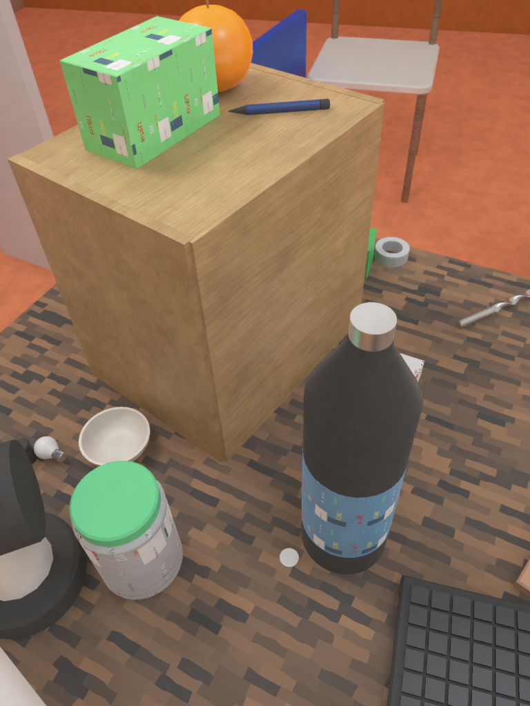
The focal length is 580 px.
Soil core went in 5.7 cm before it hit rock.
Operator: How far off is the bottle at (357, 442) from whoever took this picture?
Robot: The depth is 40.5 cm.
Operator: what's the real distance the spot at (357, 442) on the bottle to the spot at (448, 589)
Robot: Somewhere around 24.1 cm.
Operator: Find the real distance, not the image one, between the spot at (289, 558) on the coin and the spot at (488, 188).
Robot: It comes to 216.9 cm.
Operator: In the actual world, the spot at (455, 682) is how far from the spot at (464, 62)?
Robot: The distance is about 345.3 cm.
